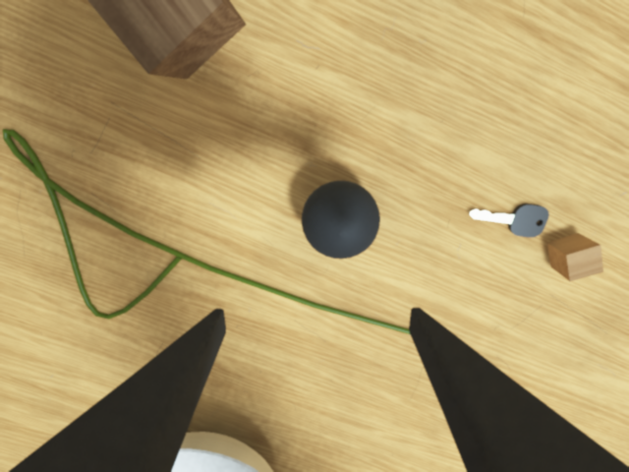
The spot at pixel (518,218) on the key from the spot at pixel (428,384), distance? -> About 5.4 in
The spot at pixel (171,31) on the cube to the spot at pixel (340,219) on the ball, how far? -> About 4.2 in
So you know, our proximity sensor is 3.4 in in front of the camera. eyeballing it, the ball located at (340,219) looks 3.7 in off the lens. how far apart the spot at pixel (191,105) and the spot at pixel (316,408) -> About 9.2 in
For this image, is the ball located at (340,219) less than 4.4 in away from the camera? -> No
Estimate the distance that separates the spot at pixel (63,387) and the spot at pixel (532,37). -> About 15.4 in
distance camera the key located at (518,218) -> About 7.9 in
